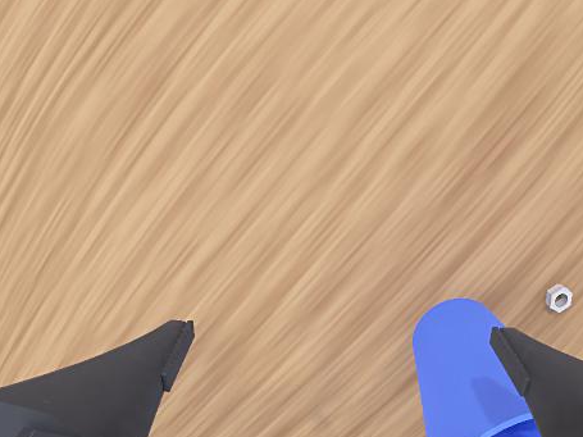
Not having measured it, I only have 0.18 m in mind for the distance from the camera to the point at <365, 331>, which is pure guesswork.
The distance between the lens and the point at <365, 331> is 0.25 m.
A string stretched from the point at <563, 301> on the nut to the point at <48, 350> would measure 0.3 m.
